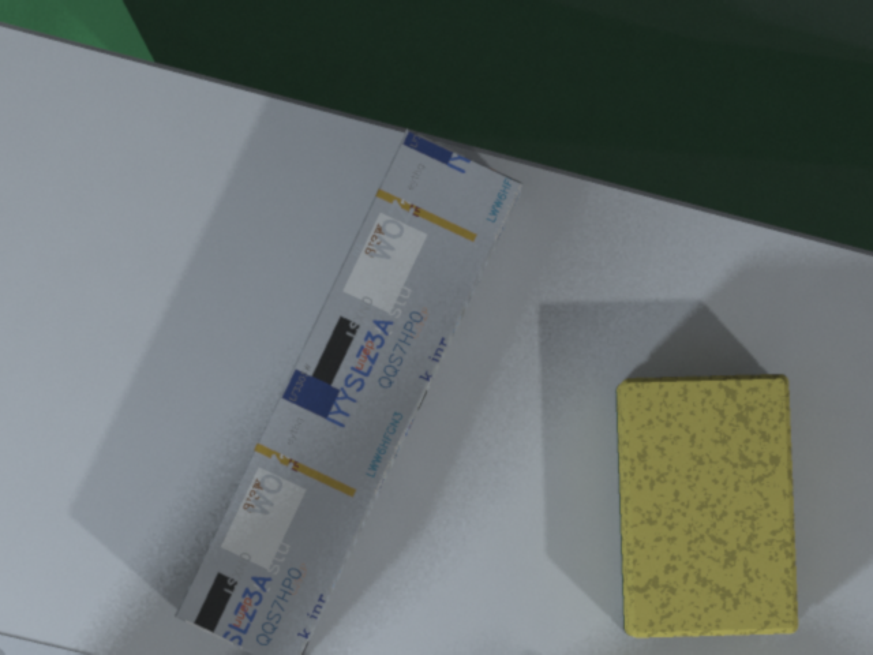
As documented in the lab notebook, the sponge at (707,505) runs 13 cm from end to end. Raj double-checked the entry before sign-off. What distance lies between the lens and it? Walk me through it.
True size: about 13.0 cm (given)
Opposite edges: (702, 375), (711, 634)
Size in pixels = sqrt((711 - 702)^2 + (634 - 375)^2) = 259 px
Focal length: about 2810 px
Depth = focal length * true size / size in pixels = 2810 * 13.0 / 259 = 141.0 cm
